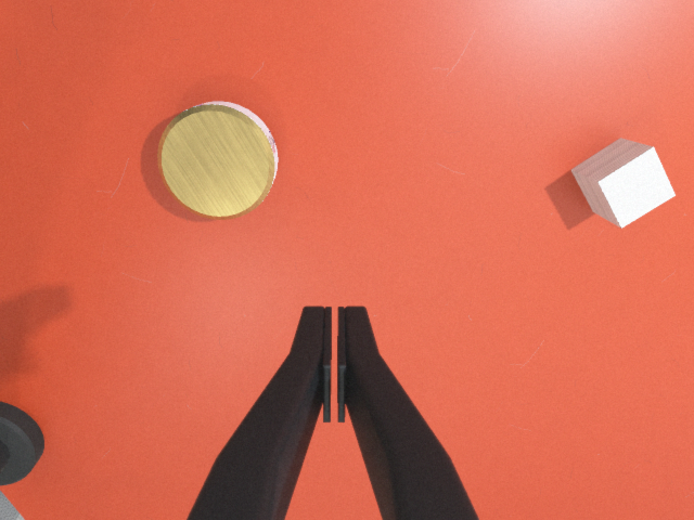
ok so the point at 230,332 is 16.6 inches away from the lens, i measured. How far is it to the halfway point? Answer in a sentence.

That would be 8.3 inches.

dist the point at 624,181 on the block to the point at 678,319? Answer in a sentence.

The vector from the point at 624,181 on the block to the point at 678,319 has a length of 6.7 inches.

